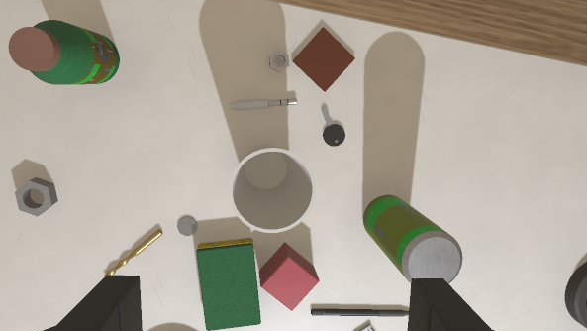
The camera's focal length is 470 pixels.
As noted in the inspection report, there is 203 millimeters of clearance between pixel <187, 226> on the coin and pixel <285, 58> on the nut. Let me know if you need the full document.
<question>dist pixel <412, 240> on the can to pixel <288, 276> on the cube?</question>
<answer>144 millimeters</answer>
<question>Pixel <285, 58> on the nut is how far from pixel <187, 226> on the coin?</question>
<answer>203 millimeters</answer>
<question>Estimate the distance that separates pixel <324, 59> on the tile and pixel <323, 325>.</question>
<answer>296 millimeters</answer>
